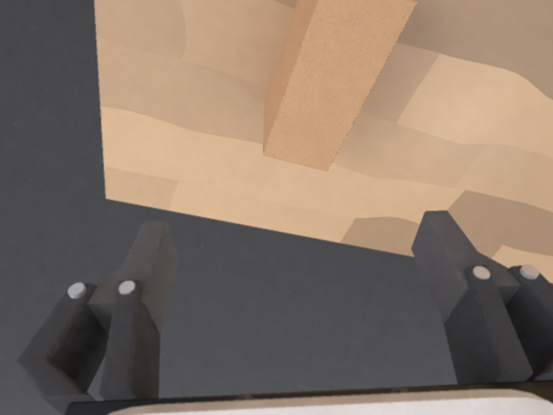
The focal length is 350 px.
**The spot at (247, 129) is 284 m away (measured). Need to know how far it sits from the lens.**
I think there's been a mix-up: it looks like 284 mm, not 284 m.

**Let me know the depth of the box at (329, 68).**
Close to 180 mm.

